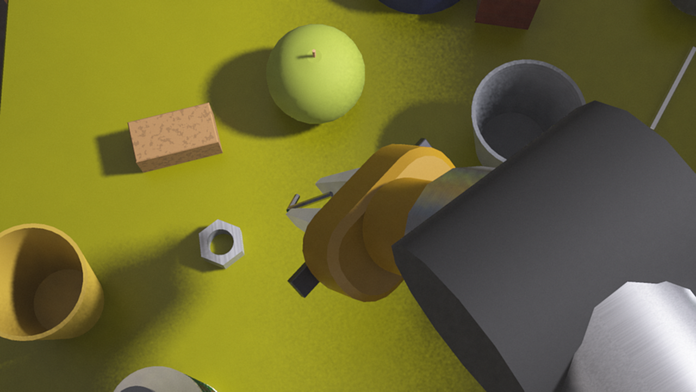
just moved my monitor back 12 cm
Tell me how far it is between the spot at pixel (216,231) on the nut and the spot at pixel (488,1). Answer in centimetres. 28.5
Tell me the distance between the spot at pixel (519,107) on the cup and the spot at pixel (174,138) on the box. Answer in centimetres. 27.9
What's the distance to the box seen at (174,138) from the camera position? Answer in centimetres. 75.5
